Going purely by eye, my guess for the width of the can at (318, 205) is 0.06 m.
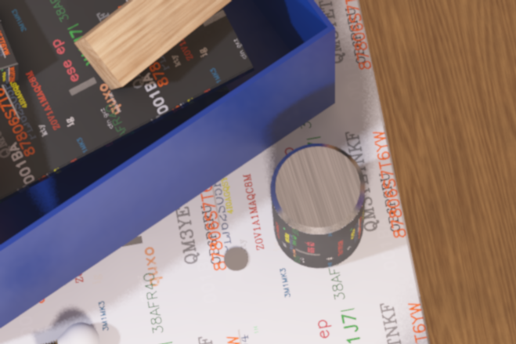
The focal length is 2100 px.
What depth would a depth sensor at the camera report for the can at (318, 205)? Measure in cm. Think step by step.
Real span ≈ 7.2 cm
Endpoints: (272, 206), (364, 206)
Apparent span = 364 - 272 = 92 px
Depth = focal length · real span / apparent span = 2100 · 7.2 / 92 = 164.3 cm
